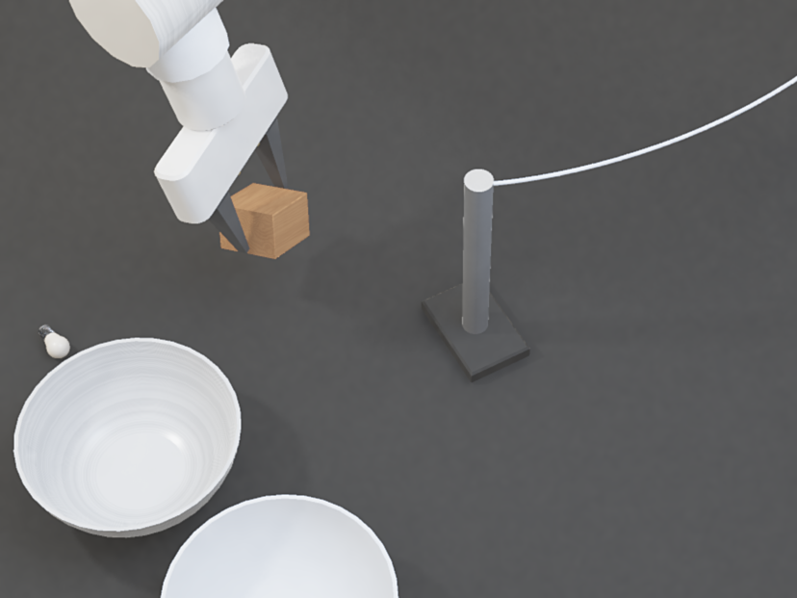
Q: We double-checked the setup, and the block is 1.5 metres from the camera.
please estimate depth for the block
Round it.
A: 1.5 metres.
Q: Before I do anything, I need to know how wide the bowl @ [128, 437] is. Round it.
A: 0.2 metres.
